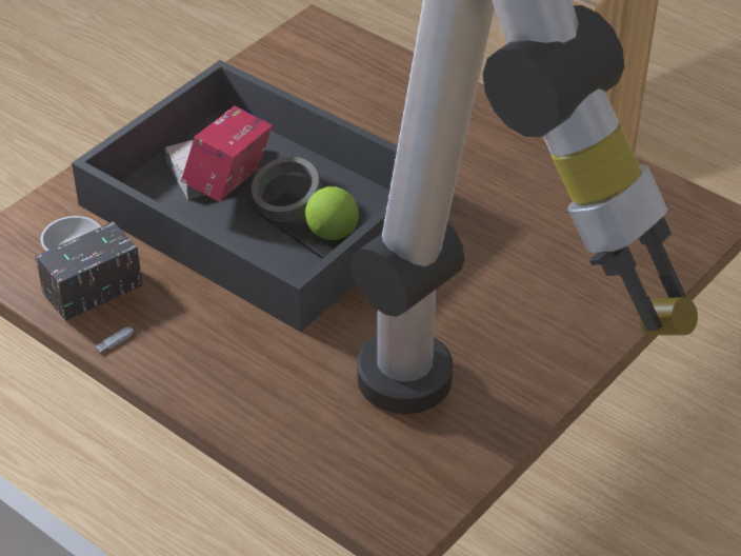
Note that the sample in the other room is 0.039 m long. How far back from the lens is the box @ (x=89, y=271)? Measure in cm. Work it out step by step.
Physical size: about 13.6 cm
Edge pixels: (42, 292), (137, 248)
Apparent size = sqrt((137 - 42)^2 + (292 - 248)^2) = 105 px
Focal length: about 1580 px
Depth = focal length * physical size / apparent size = 1580 * 13.6 / 105 = 204.6 cm
